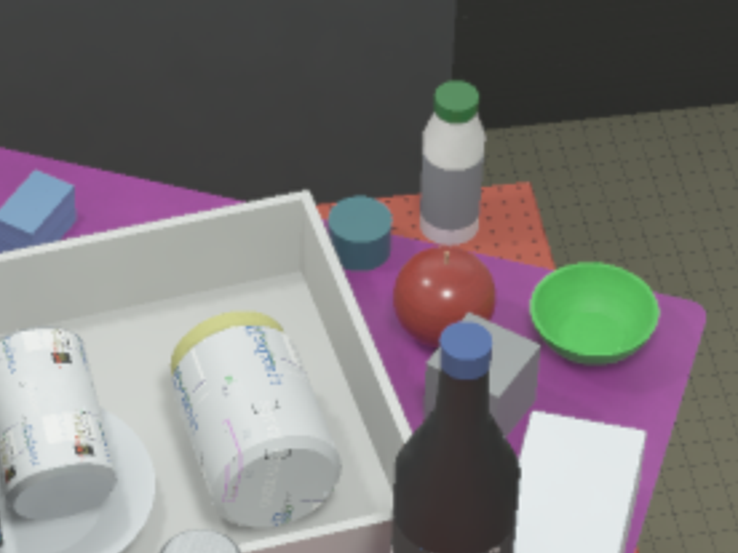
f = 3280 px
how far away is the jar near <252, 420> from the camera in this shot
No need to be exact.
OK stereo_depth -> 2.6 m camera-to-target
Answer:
2.6 m
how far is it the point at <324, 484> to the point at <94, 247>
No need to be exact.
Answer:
About 0.3 m
